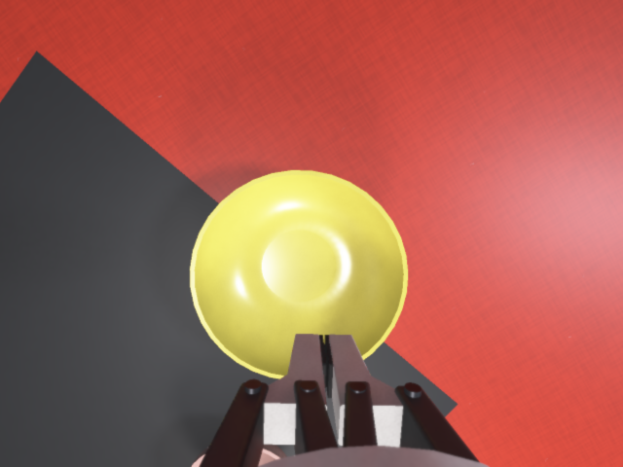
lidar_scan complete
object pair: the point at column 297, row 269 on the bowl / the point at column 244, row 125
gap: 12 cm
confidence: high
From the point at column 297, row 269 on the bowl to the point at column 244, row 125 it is 12 cm.
